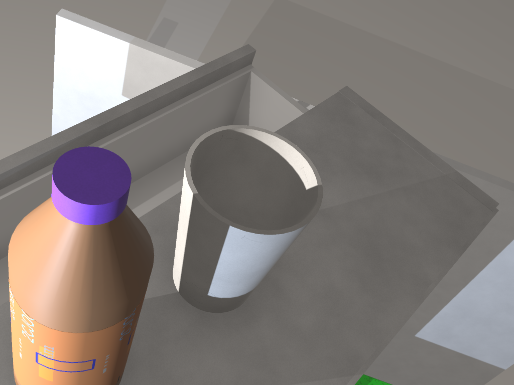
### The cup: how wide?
7.6 cm

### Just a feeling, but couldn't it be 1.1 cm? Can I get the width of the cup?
7.6 cm

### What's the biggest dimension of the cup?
12.4 cm

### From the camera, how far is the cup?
41.6 cm

